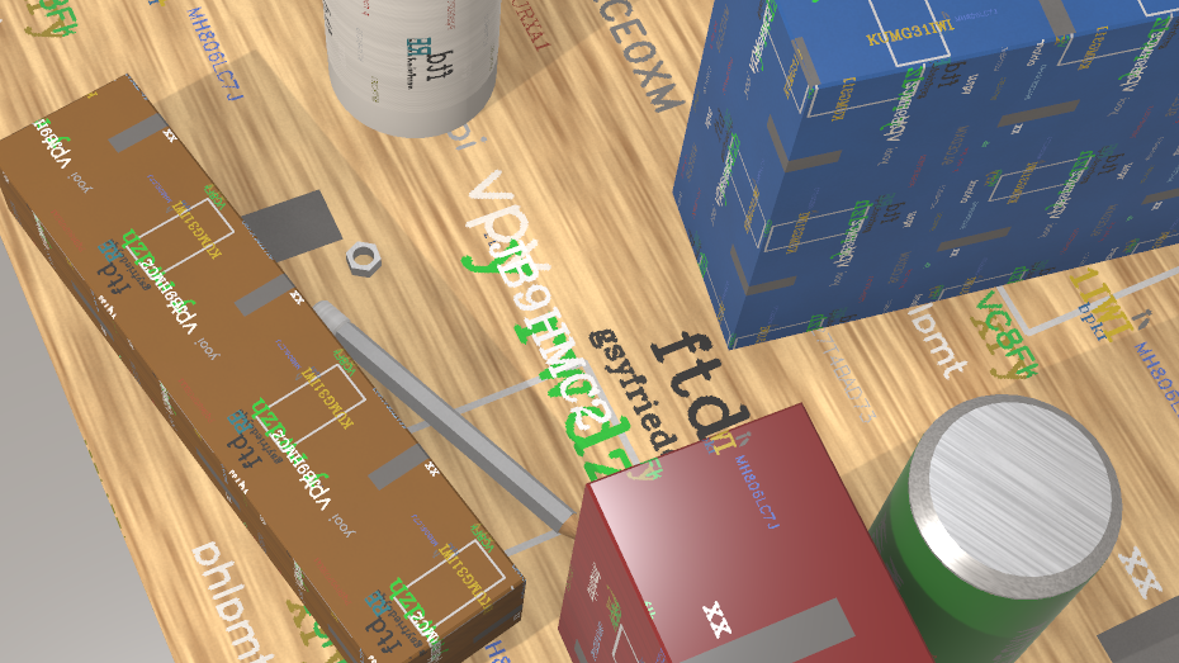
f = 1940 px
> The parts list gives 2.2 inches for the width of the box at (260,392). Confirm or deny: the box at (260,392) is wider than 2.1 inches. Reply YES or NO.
YES
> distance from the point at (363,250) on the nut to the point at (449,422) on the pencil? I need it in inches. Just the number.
2.8
